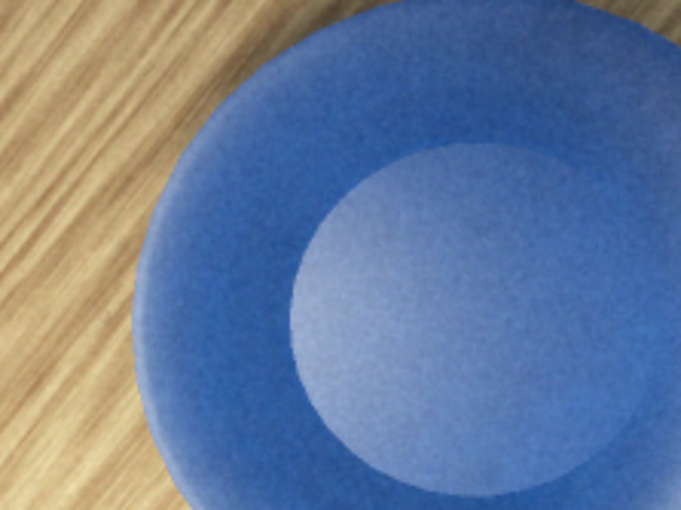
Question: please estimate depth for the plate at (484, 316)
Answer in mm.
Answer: 257

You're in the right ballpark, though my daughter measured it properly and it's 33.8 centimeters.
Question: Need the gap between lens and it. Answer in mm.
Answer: 338

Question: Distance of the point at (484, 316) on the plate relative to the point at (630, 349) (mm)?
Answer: 44

